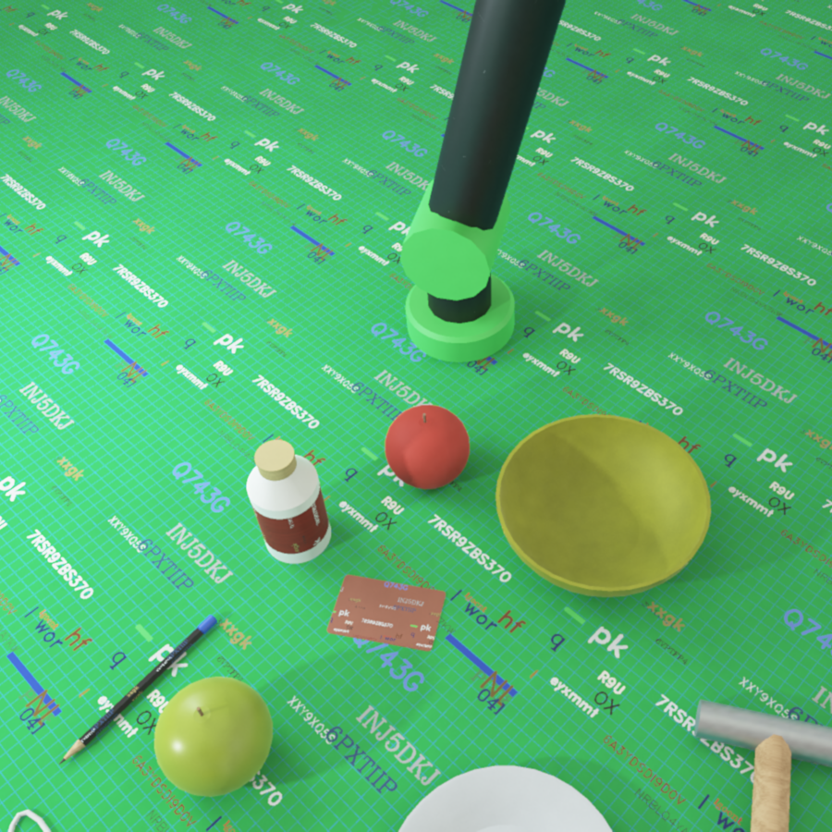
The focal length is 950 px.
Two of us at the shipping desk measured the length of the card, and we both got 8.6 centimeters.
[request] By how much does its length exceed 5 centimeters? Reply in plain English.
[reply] It works out to 3.6 centimeters.
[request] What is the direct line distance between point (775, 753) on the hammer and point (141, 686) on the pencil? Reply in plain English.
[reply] It comes to 47 centimeters.
